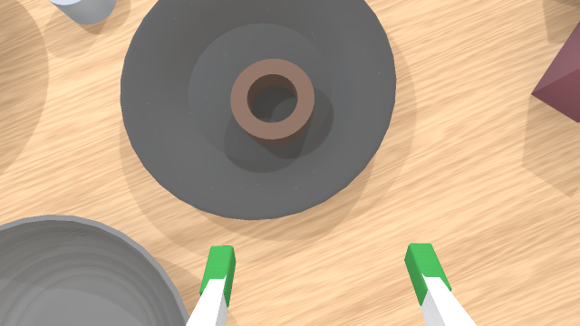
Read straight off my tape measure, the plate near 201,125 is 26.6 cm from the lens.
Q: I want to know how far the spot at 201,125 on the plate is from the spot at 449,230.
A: 21.3 cm
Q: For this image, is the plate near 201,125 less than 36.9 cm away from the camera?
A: Yes
